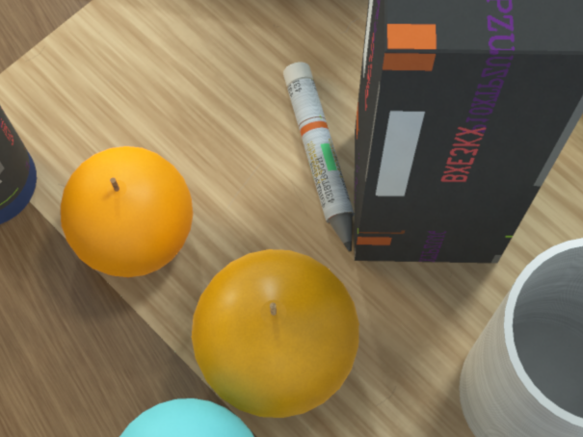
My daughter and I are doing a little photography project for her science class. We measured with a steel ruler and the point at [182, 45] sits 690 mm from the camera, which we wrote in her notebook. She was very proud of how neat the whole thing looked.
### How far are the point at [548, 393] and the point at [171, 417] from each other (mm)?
224

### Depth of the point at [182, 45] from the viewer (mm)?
690

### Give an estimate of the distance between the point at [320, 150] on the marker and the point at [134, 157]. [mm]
121

